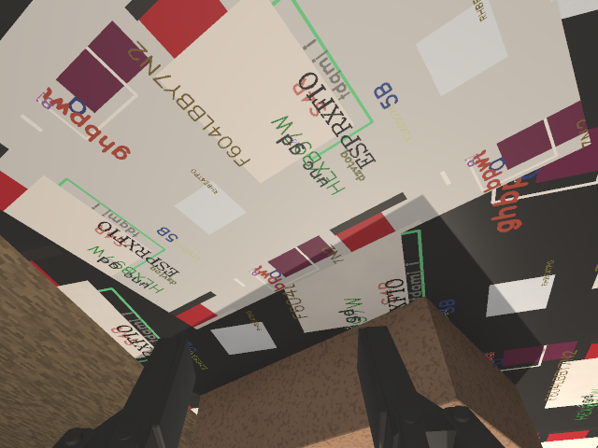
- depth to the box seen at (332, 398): 0.29 m
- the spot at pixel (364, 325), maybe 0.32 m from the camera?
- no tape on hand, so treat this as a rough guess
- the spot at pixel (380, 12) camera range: 0.16 m
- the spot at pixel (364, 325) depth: 0.31 m
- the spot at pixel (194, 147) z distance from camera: 0.2 m
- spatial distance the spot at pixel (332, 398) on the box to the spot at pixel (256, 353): 0.08 m
